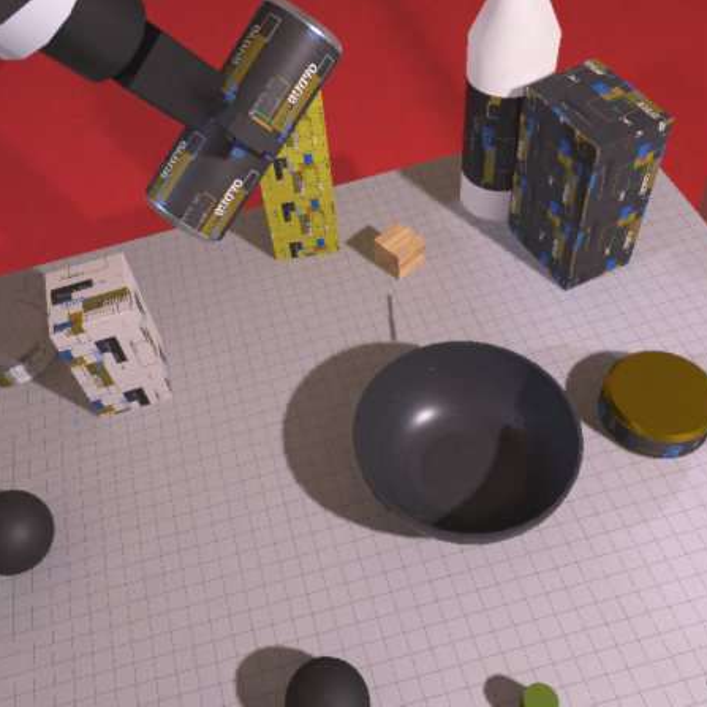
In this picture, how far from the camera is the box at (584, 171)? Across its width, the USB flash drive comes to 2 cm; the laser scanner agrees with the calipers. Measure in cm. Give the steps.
True size ≈ 11.8 cm
Endpoints: (515, 154), (649, 196)
Apparent size = sqrt((649 - 515)^2 + (196 - 154)^2) = 140 px
Focal length ≈ 780 px
Distance from the camera = focal length * true size / apparent size = 780 * 11.8 / 140 = 65.7 cm
